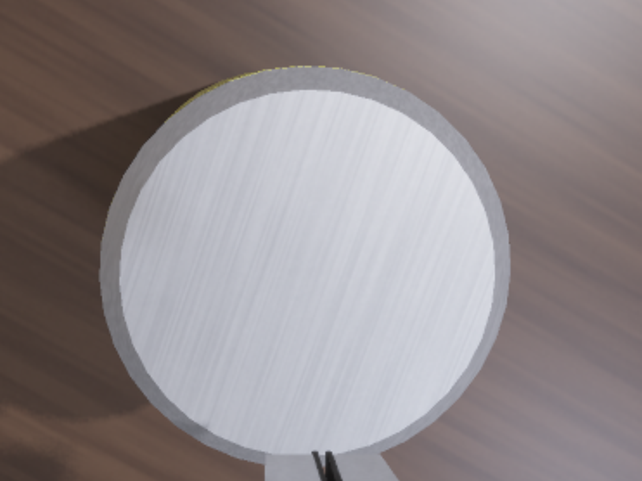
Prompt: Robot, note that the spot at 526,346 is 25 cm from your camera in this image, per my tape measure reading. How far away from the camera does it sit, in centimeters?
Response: 25 cm.

